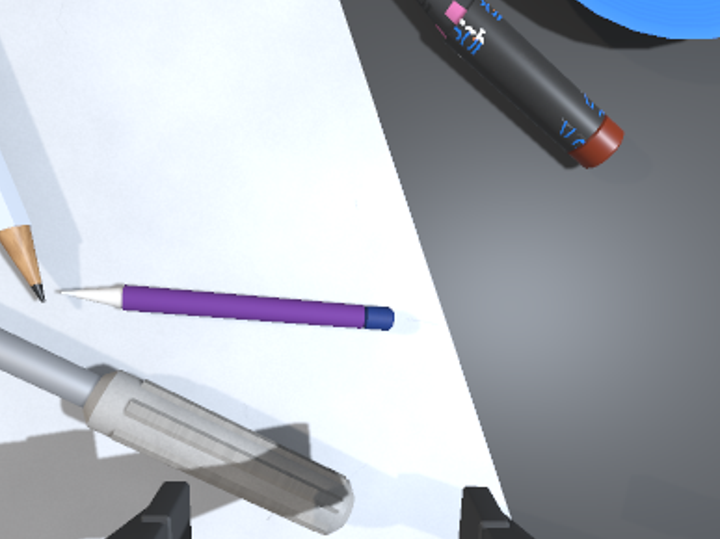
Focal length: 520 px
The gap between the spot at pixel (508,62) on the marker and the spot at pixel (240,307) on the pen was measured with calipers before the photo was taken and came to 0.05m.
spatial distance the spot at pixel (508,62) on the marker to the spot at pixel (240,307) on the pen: 0.05m
